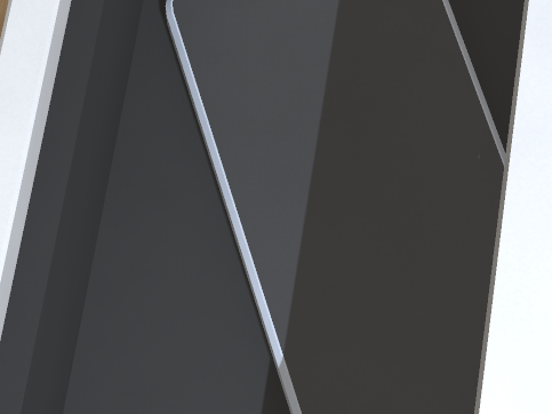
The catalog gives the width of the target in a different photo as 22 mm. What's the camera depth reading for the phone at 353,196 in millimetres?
630 mm

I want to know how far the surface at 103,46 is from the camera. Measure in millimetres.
585 mm

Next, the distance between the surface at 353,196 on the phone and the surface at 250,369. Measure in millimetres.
54 mm

